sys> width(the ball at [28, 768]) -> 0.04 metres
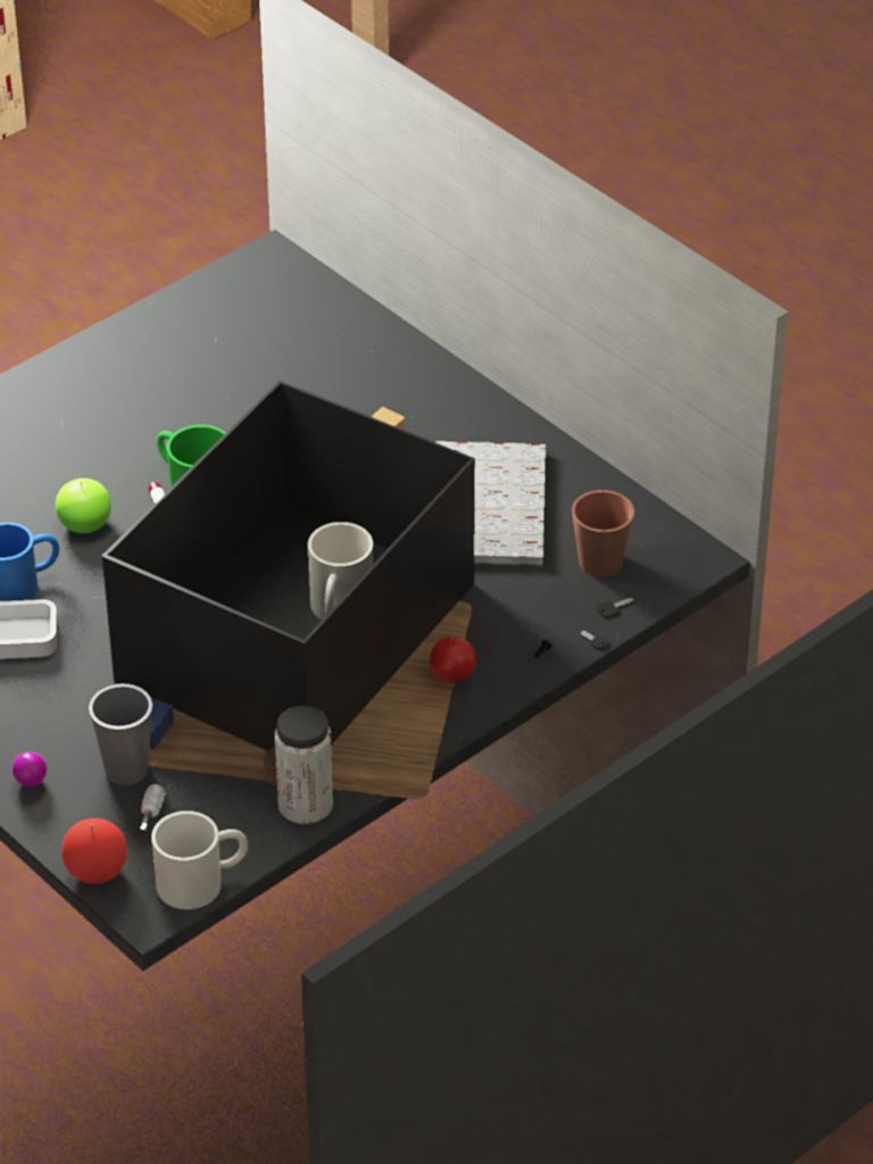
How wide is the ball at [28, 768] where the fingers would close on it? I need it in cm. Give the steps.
Real span = 4.0 cm (as stated)
So the width is 4.0 cm.
